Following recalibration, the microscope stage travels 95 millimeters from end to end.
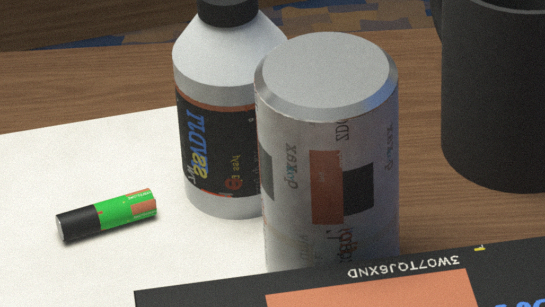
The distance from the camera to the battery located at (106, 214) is 1028 millimeters.
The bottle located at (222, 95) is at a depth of 988 millimeters.
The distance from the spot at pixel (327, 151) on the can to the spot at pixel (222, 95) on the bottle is 89 millimeters.
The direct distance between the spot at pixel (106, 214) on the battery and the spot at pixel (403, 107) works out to 183 millimeters.
